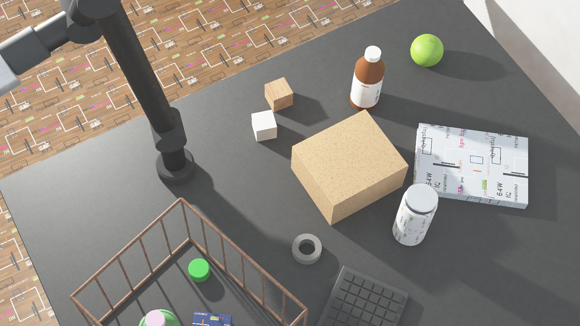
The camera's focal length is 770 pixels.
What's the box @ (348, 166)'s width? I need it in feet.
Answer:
0.6
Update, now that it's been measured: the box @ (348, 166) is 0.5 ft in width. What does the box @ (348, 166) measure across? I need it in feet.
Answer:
0.5
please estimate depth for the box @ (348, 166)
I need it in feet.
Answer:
3.9
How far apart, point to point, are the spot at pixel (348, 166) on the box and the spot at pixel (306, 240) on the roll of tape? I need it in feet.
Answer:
0.4
